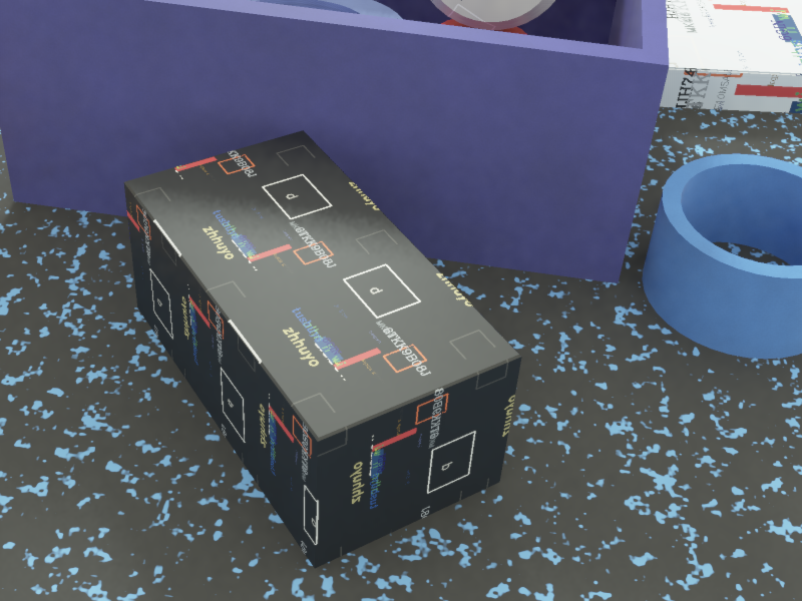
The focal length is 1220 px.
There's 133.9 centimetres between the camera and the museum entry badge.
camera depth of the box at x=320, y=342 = 44.1 centimetres
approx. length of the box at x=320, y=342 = 17.8 centimetres
